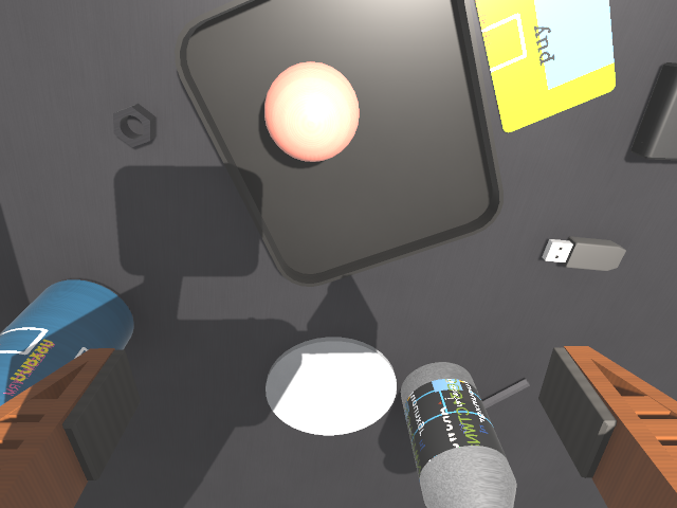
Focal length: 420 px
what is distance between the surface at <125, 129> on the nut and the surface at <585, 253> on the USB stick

Around 9.7 in.

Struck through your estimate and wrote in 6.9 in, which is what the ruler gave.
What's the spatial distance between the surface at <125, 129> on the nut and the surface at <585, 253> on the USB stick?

6.9 in.

